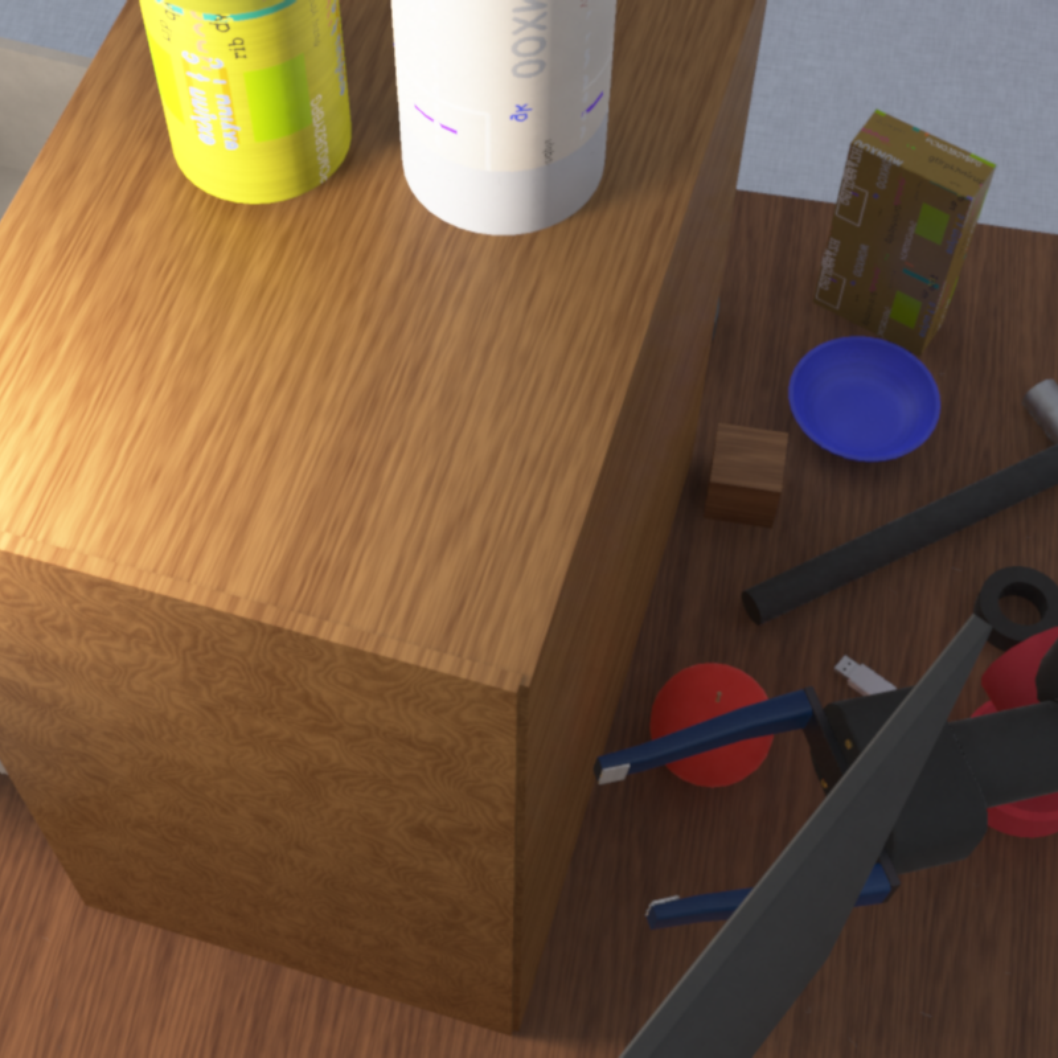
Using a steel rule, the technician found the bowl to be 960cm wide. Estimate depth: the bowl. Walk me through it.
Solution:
960cm can't be right, so I'll go by the picture.
Physical size ≈ 10.3 cm
Edge pixels: (790, 398), (939, 398)
Apparent size = 939 - 790 = 149 px
Focal length ≈ 1840 px
Depth = focal length · physical size / apparent size = 1840 · 10.3 / 149 = 127.2 cm
